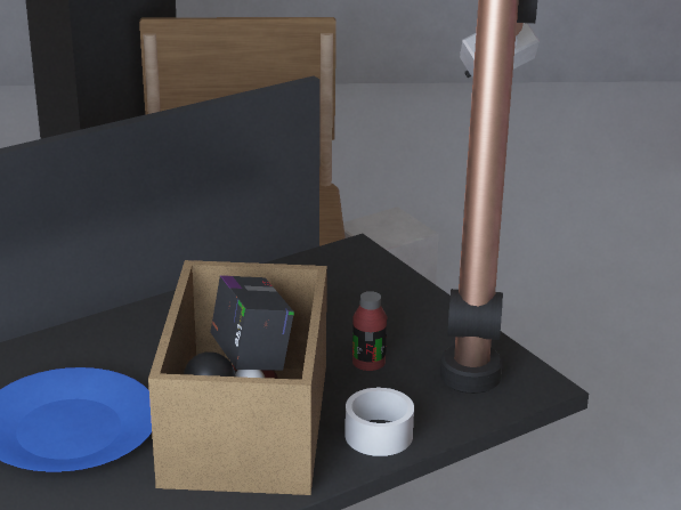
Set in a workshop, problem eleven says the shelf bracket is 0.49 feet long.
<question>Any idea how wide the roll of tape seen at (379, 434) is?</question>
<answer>0.3 feet</answer>
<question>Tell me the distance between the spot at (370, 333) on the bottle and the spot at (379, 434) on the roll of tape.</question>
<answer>0.7 feet</answer>
